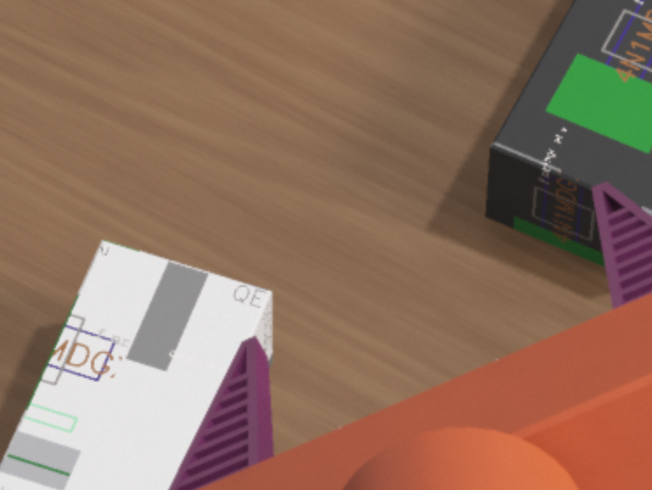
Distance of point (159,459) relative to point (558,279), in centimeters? 13.2cm.
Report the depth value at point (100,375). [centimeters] 108.4cm.
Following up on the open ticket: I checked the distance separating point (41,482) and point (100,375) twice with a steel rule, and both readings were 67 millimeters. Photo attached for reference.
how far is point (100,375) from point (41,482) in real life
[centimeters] 6.7cm.
